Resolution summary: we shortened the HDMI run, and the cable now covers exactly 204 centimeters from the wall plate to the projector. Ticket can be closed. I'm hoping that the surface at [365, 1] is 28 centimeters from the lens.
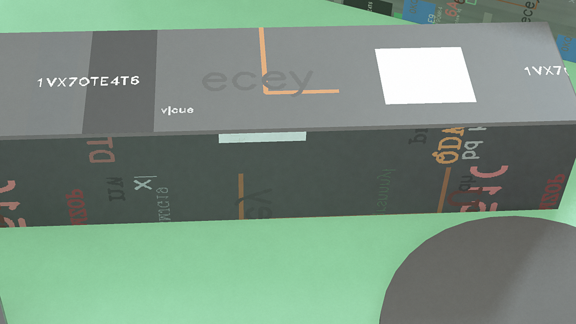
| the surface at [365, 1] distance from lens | 38 centimeters. |
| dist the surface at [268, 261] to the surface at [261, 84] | 5 centimeters. |
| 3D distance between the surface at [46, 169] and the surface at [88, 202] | 2 centimeters. |
